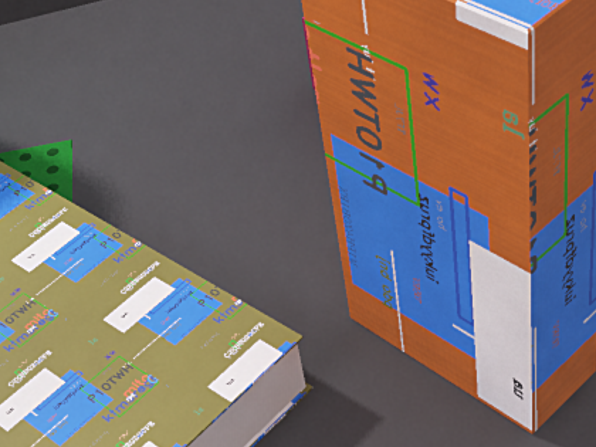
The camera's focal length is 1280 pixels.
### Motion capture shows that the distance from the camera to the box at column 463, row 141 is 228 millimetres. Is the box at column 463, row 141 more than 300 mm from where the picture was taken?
nope

